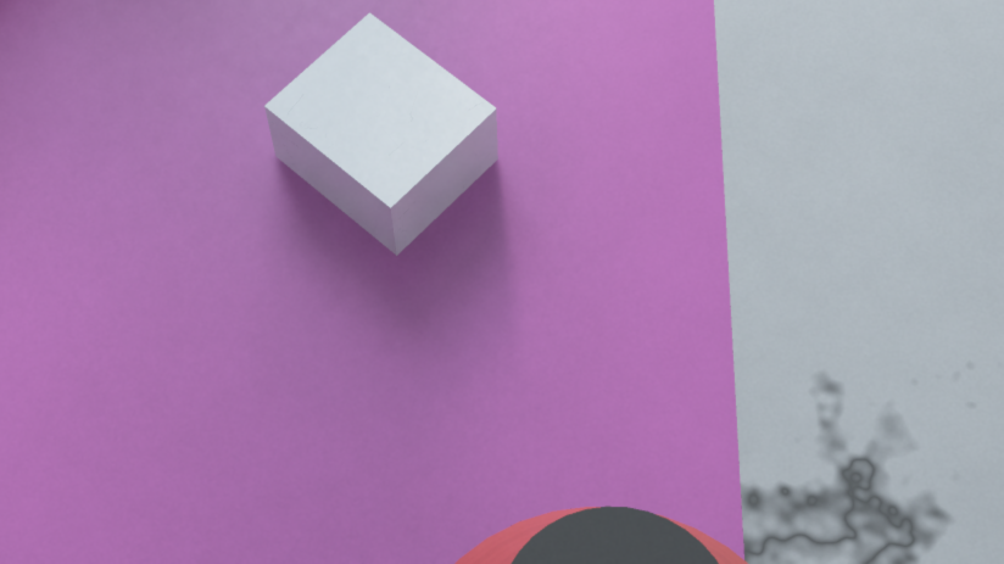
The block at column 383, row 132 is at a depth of 0.417 meters.
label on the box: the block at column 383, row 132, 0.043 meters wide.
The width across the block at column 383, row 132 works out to 0.043 meters.
